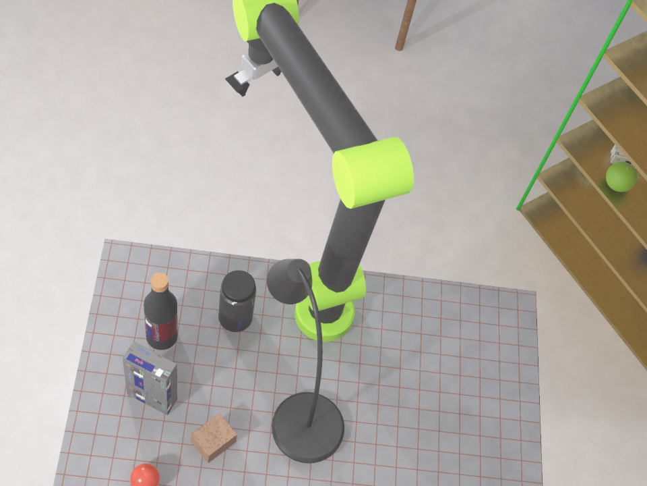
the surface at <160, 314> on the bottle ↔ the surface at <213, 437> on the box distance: 0.24 metres
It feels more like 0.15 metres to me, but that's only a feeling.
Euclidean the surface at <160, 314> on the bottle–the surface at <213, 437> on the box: 0.24 metres
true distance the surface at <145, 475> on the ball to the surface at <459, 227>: 1.66 metres
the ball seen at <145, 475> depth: 1.79 metres
